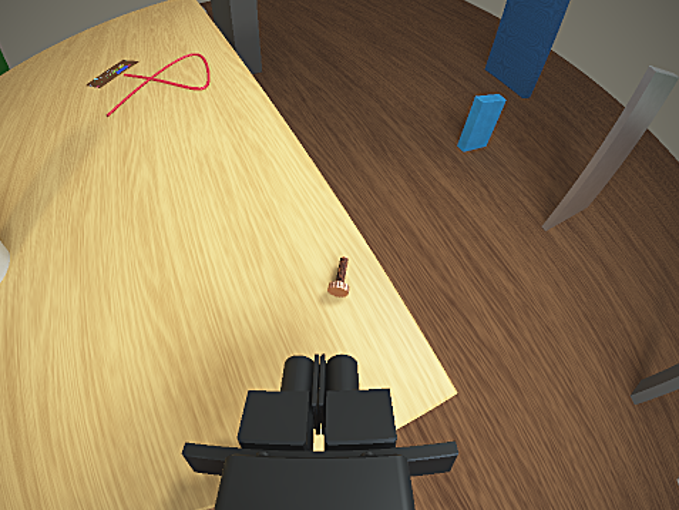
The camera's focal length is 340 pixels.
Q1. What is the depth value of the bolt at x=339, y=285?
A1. 22 cm.

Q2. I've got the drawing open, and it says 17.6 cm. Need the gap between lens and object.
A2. 17.6 cm.

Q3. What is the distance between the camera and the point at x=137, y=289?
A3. 17.8 cm.

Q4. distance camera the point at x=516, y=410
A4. 79.6 cm.

